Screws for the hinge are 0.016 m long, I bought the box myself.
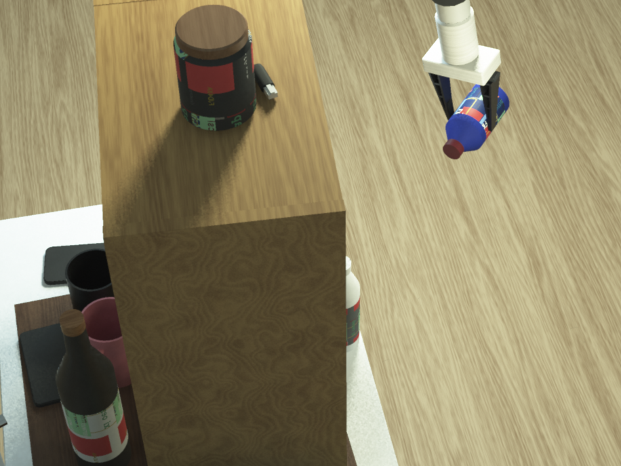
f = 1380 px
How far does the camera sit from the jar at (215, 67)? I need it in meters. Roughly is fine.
1.5 m
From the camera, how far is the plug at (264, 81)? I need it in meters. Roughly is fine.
1.6 m
